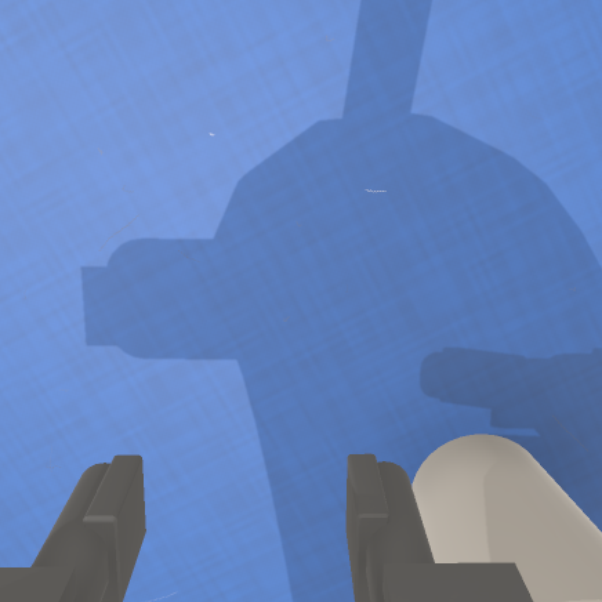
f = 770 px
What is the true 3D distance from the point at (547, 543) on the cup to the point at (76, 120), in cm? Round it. roughly 19 cm
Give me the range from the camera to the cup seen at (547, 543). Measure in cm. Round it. Depth: 20 cm.
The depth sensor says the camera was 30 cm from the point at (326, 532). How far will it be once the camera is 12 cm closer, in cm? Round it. It works out to 18 cm.
